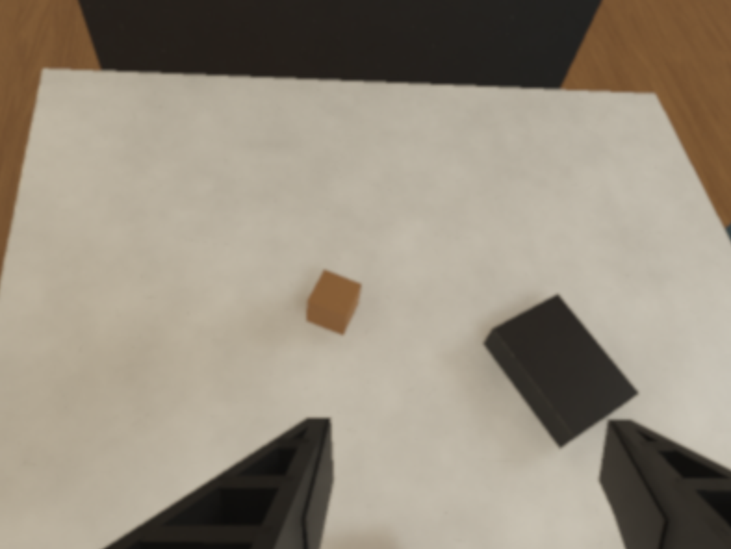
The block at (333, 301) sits 40 cm from the camera.
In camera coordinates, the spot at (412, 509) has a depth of 36 cm.
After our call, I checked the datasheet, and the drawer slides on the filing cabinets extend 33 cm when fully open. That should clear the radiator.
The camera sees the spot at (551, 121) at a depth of 58 cm.
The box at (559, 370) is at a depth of 40 cm.
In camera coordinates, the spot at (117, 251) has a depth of 44 cm.
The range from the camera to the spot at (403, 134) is 54 cm.
